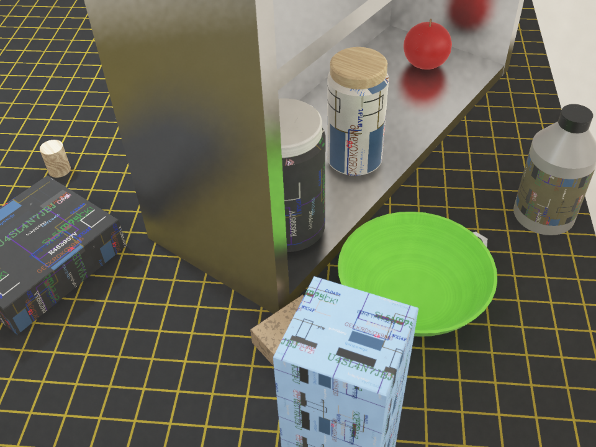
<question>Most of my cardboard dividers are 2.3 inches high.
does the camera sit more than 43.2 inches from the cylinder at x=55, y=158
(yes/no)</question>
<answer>no</answer>
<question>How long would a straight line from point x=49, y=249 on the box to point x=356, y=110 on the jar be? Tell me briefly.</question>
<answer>Just about 13.7 inches.</answer>
